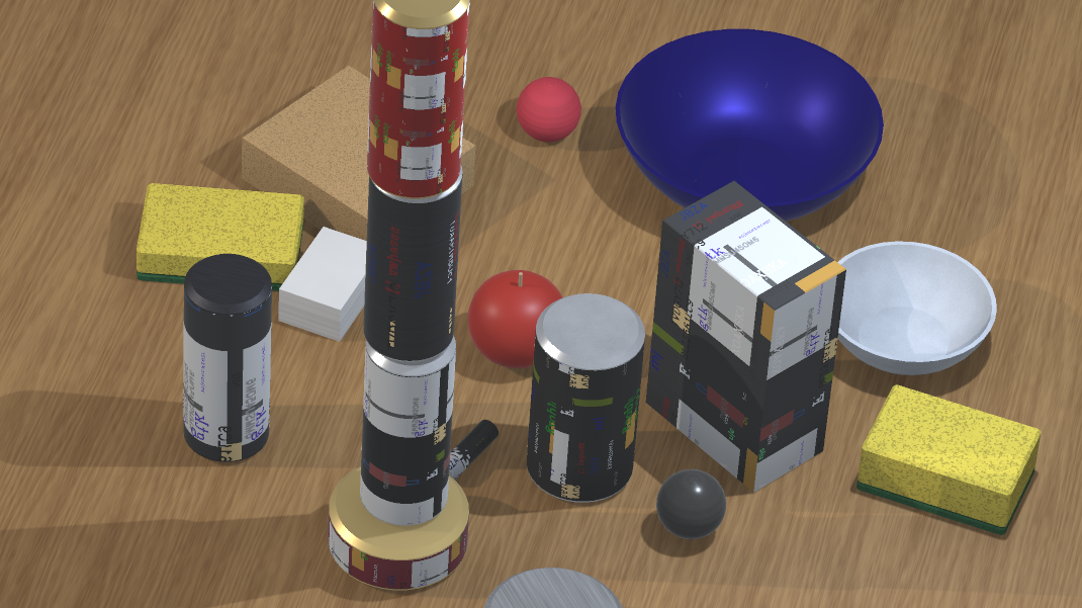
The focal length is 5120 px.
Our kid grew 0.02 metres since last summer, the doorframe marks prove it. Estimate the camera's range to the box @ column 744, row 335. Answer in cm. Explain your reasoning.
Physical span ≈ 11.8 cm
Opposite edges: (653, 325), (836, 348)
Span in the image = √((836 − 653)² + (348 − 325)²) = 184 px
Depth = focal length × physical span / span in the image = 5120 × 11.8 / 184 = 328.3 cm
